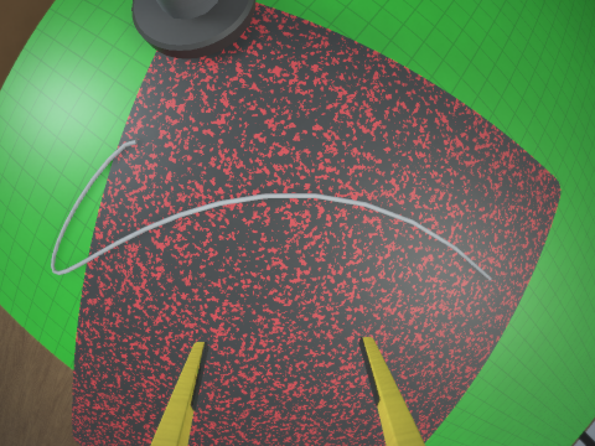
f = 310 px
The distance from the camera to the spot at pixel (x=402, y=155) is 22 cm.
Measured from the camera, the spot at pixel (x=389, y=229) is 23 cm away.
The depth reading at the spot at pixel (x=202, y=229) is 21 cm.
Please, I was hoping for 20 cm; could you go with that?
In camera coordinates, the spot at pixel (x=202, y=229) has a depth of 21 cm.
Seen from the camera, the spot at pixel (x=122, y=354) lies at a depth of 22 cm.
